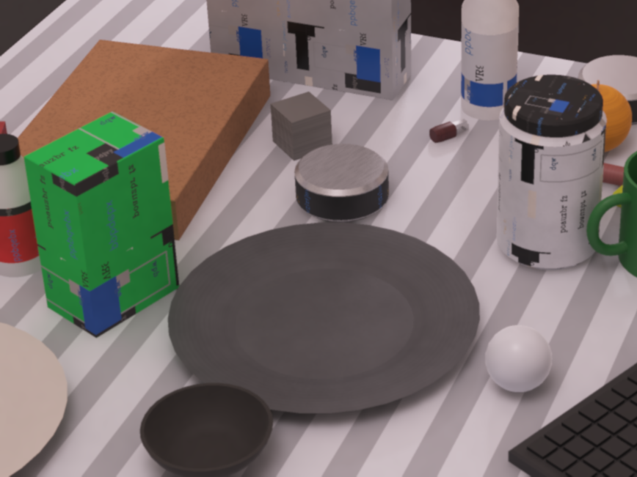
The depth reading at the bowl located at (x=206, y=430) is 131 centimeters.
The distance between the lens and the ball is 131 centimeters.
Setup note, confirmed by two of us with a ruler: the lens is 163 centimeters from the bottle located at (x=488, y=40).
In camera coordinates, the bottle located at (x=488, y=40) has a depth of 163 centimeters.
